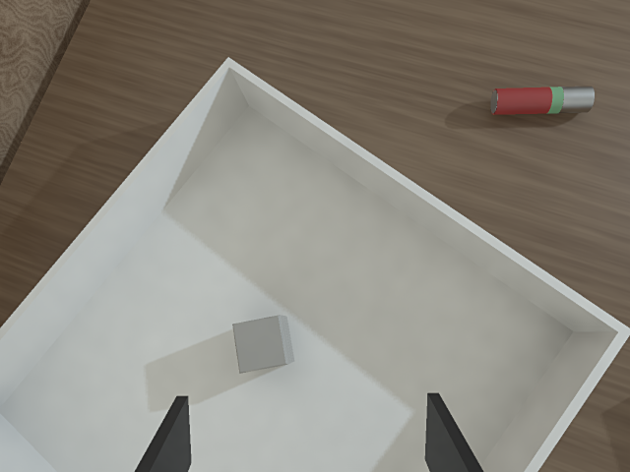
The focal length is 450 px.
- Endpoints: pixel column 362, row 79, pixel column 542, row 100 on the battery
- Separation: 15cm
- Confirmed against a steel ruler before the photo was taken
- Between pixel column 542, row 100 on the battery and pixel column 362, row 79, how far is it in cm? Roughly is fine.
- 15cm.
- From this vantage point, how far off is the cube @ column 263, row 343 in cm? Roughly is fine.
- About 33cm.
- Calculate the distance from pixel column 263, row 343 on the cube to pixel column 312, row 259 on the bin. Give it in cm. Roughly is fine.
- About 8cm.
